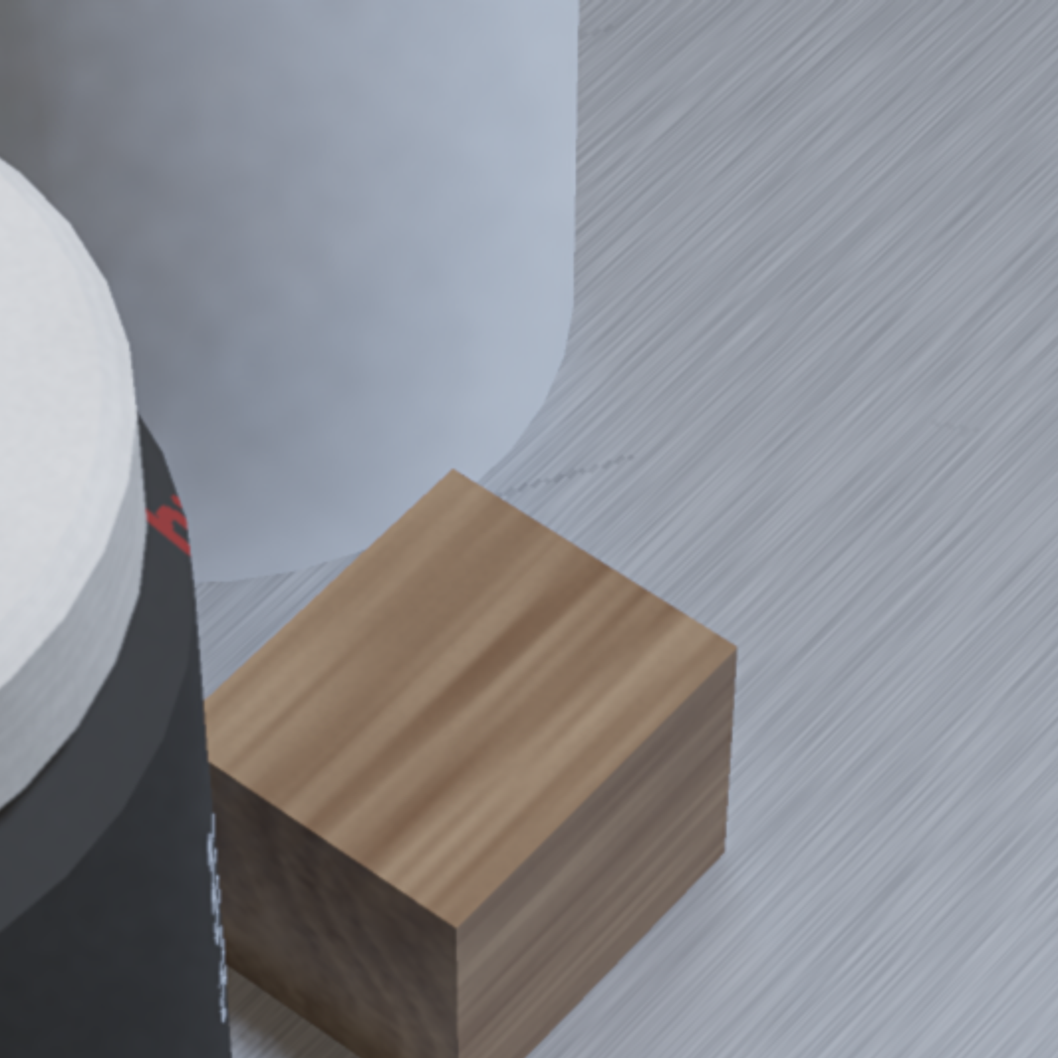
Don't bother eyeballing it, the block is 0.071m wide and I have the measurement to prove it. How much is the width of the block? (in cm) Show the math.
Real size ≈ 7.1 cm, as given
No estimate is needed, so the answer is 7.1 cm.
